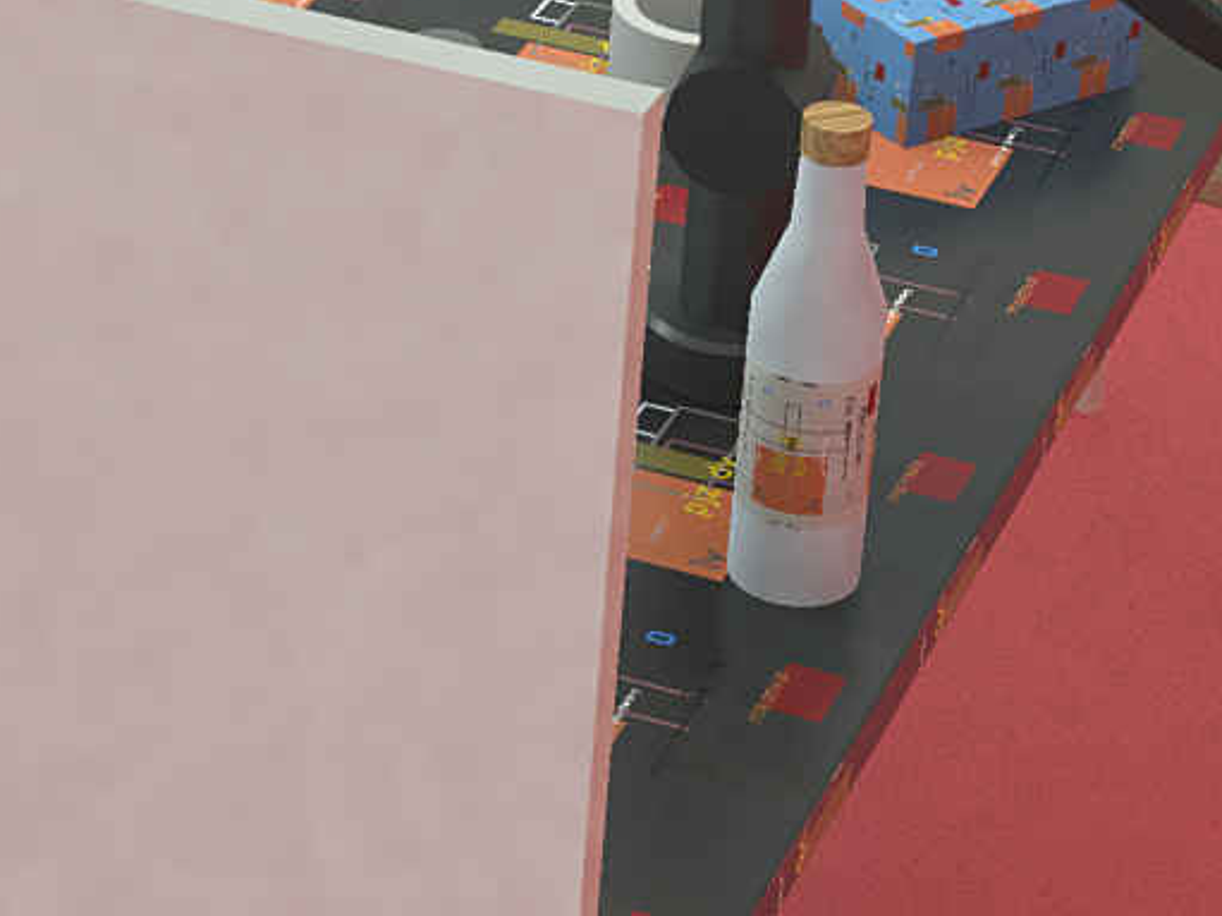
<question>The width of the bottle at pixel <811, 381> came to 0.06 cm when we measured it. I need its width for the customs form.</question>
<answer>Roughly 0.06 metres. The 0.06 cm figure must have the wrong number or unit.</answer>
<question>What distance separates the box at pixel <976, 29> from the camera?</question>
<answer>approximately 2.55 metres</answer>
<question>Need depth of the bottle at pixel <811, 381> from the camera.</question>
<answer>approximately 2.1 metres</answer>
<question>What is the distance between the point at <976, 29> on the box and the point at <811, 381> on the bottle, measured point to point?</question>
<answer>approximately 0.5 metres</answer>
